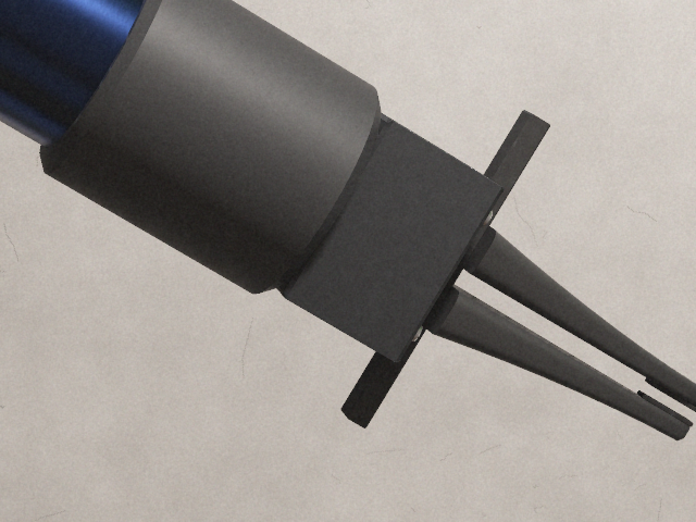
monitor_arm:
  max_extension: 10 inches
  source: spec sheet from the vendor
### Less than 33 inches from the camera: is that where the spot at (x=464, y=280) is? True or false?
false

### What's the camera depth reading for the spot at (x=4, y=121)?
28.8 inches

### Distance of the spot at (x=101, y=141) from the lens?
28.1 inches

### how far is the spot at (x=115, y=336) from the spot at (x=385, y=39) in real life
5.4 inches

